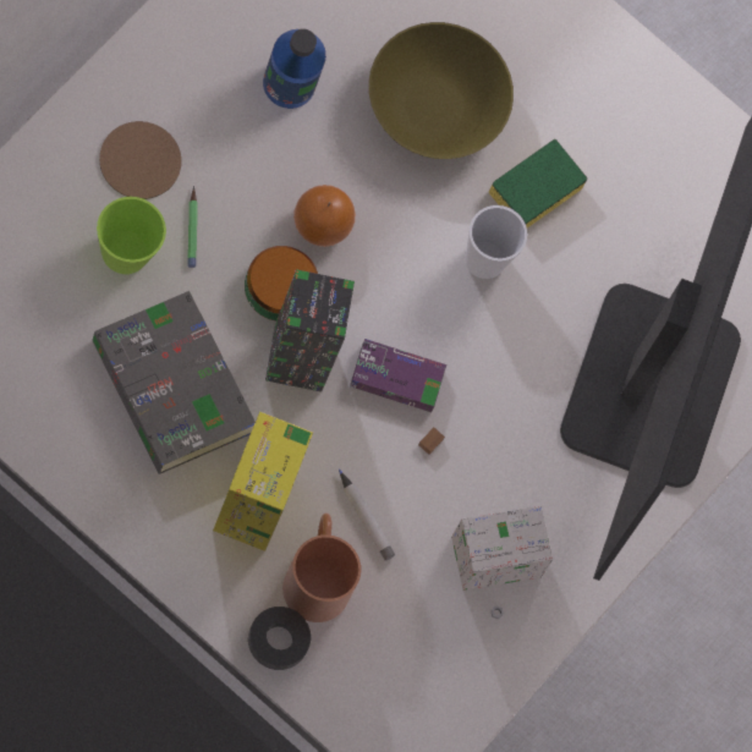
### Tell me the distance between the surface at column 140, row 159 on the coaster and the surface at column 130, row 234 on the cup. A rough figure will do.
It comes to 0.1 m.

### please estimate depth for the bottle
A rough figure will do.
Its depth is about 5.5 m.

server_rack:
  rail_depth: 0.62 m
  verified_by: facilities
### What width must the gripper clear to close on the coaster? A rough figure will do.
Approximately 0.1 m.

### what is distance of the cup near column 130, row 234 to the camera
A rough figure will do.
5.5 m or so.

